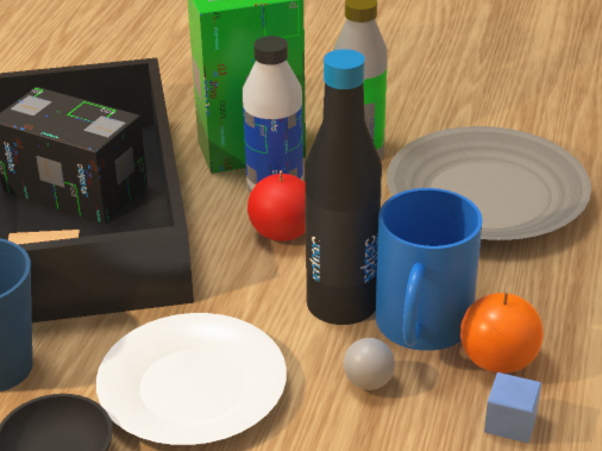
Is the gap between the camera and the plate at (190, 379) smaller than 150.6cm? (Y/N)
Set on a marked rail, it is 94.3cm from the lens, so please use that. Y
